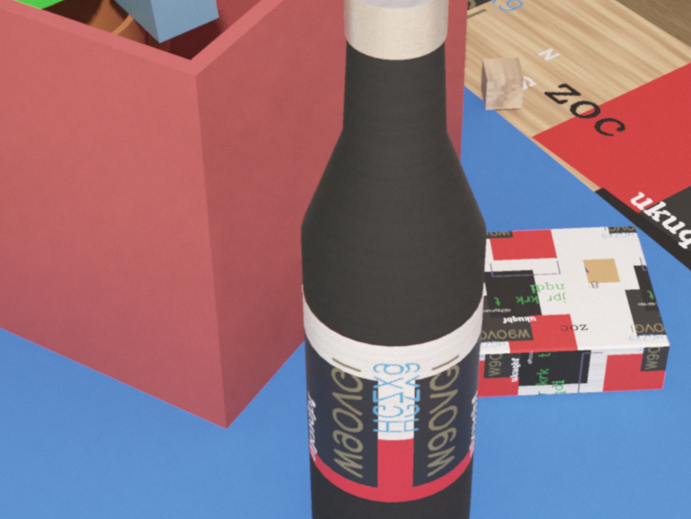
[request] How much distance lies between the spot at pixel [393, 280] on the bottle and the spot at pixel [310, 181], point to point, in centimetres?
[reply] From the spot at pixel [393, 280] on the bottle to the spot at pixel [310, 181] it is 14.6 cm.
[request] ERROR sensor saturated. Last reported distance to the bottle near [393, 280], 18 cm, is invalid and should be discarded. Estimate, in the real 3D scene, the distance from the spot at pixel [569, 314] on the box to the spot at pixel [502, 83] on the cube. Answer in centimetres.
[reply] The segment joining the spot at pixel [569, 314] on the box and the spot at pixel [502, 83] on the cube has a length of 17.8 cm.
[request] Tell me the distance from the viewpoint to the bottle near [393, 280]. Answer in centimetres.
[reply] The bottle near [393, 280] sits 49.2 cm from the camera.
